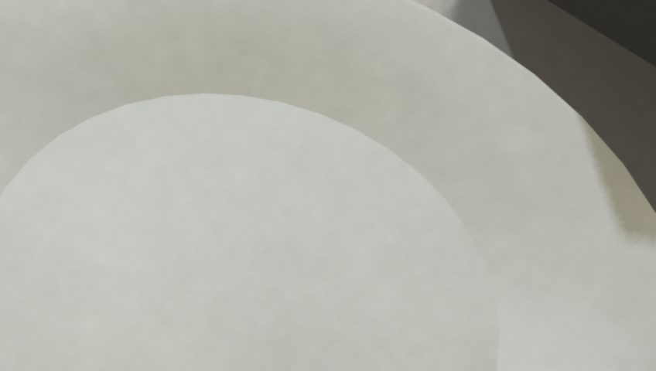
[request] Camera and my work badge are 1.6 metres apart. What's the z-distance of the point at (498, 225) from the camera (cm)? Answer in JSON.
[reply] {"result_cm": 33}
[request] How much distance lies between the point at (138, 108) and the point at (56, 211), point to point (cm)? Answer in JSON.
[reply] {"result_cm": 4.9}
